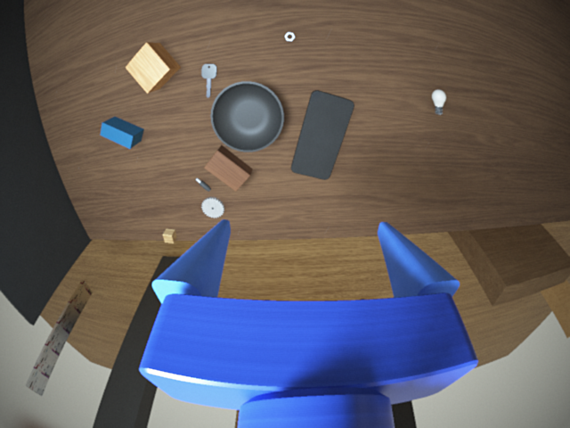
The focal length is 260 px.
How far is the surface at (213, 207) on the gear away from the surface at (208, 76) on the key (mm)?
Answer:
246
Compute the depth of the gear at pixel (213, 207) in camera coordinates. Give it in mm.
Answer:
486
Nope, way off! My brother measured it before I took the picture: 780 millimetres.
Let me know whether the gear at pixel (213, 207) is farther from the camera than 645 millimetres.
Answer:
Yep.
